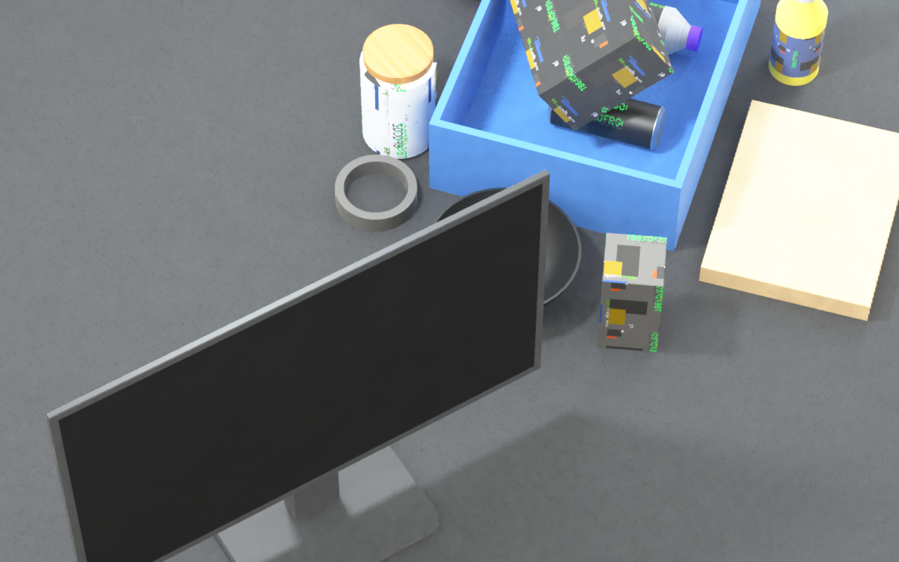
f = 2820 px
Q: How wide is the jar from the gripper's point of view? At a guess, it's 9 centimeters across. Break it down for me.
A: Depth ≈ 329.0 cm
Opposite edges: (361, 91), (436, 91)
Span in the image = 436 - 361 = 75 px
Real span = depth × span in the image / focal length = 329.0 × 75 / 2820 = 8.8 cm
